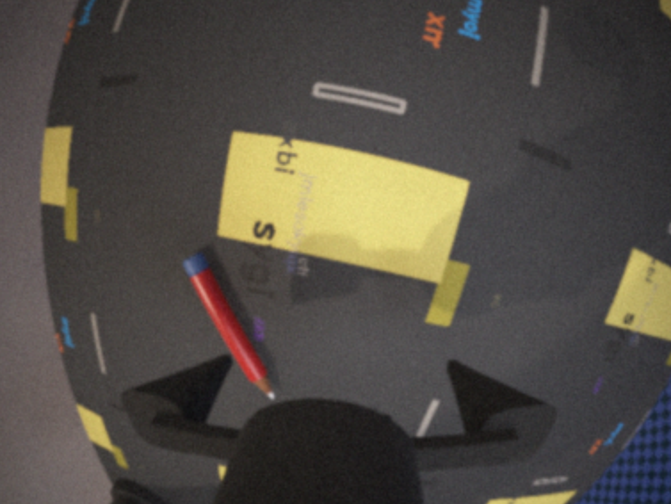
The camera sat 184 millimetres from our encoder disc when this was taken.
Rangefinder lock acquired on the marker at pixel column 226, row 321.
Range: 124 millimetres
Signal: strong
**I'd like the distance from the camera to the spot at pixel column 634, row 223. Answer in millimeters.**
105 millimetres

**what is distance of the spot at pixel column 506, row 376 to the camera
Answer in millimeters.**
130 millimetres

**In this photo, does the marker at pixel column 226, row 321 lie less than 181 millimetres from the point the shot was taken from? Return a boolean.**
true

